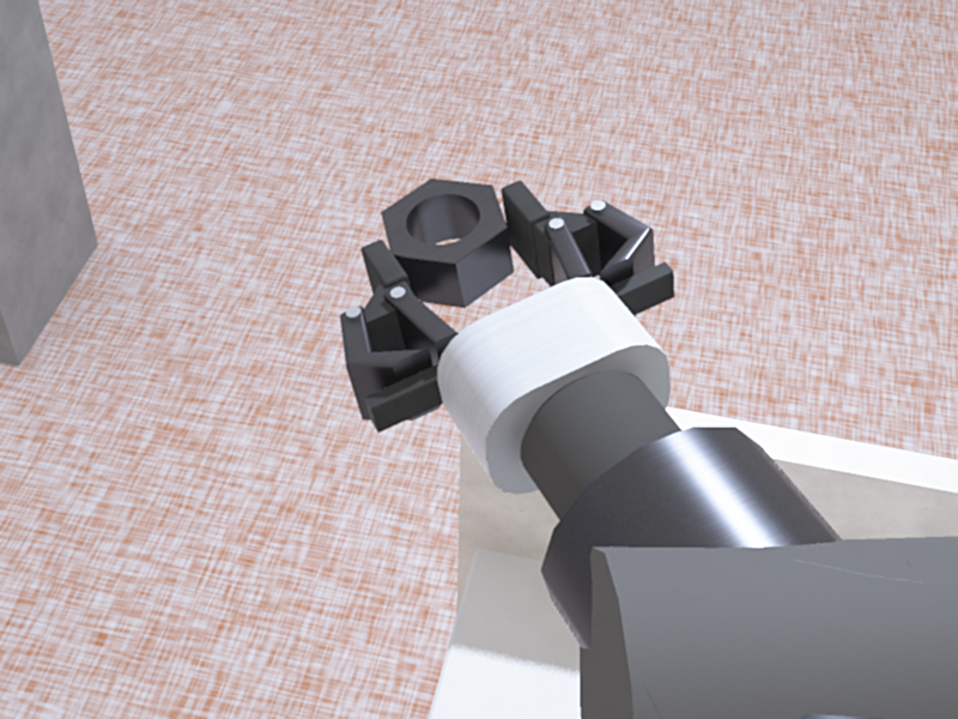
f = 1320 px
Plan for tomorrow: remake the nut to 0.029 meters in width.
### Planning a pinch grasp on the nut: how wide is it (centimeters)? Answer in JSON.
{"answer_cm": 3.7}

